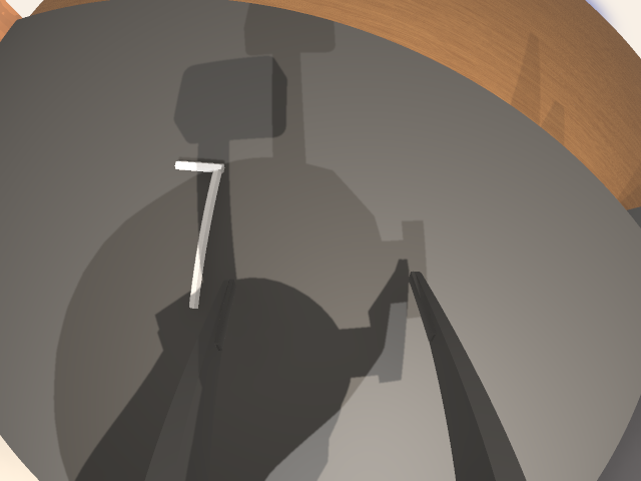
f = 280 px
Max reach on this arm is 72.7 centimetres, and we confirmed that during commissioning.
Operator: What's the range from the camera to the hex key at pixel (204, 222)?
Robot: I'd say 13.7 centimetres.
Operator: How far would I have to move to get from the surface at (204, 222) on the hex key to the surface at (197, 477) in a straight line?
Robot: 11.6 centimetres
